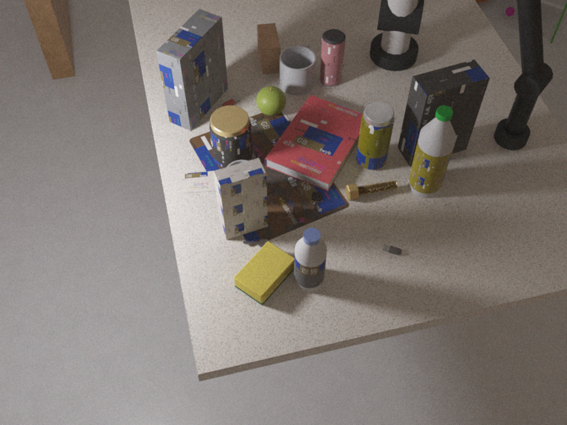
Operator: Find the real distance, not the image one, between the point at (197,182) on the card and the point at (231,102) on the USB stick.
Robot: Approx. 0.8 ft.
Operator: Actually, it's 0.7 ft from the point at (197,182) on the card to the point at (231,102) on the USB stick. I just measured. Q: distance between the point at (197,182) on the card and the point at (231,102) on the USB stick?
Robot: 0.7 ft.
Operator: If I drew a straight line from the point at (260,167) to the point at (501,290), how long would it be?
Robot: Approx. 1.5 ft.
